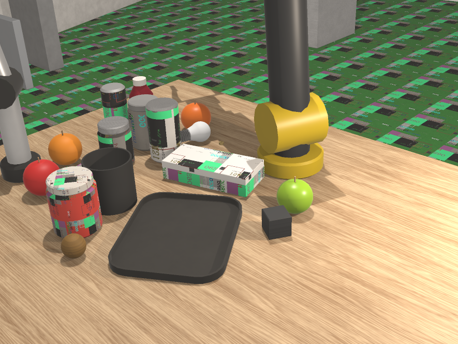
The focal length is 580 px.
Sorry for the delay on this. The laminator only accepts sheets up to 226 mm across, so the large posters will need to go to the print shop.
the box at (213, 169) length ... 191 mm
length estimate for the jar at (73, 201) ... 114 mm
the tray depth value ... 945 mm
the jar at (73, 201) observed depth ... 925 mm
